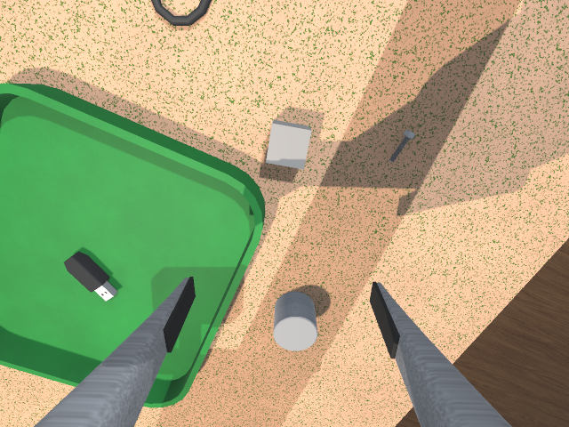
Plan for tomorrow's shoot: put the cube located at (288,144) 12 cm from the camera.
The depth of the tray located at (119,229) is 21.3 cm.
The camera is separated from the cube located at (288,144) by 17.1 cm.
